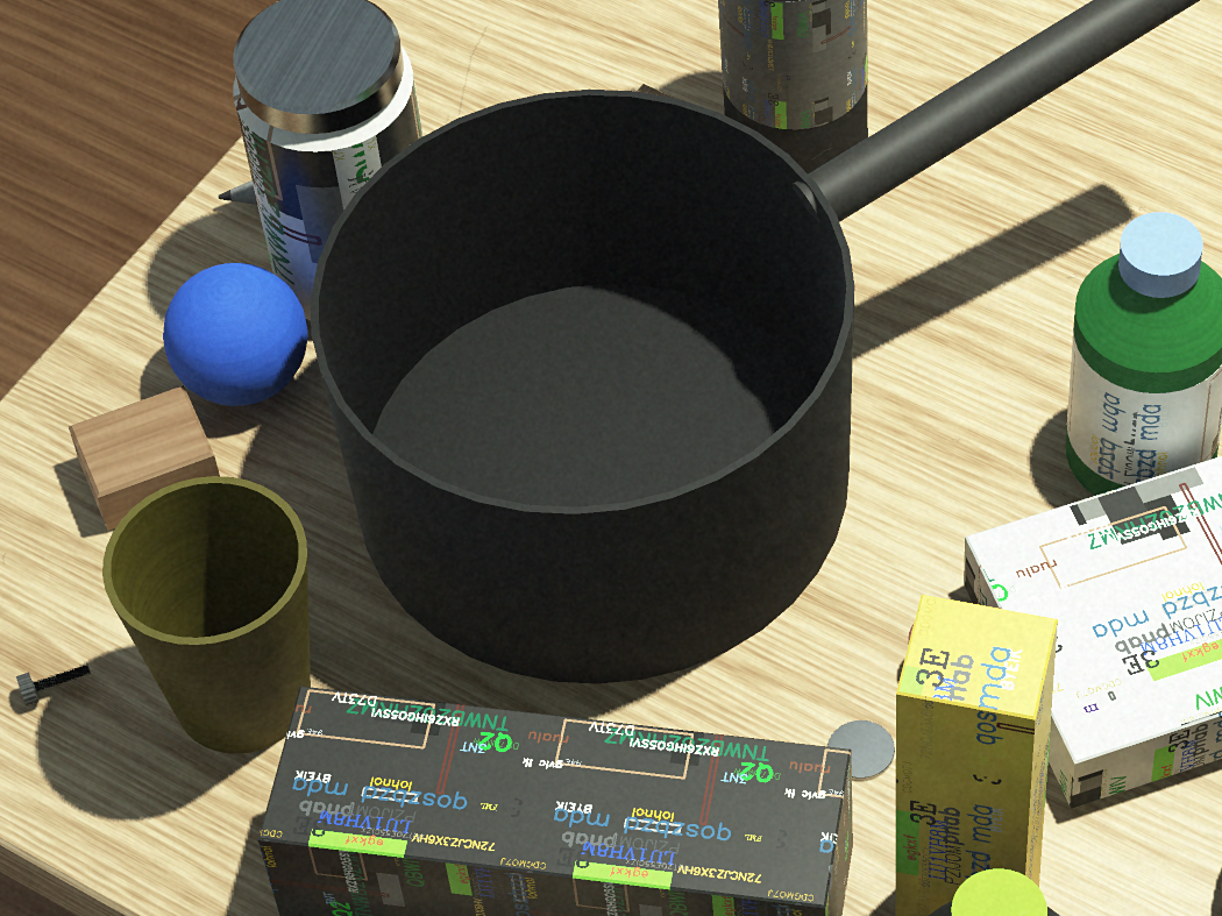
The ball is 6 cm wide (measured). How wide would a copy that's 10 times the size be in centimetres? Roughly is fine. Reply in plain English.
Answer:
That comes to 60 cm.
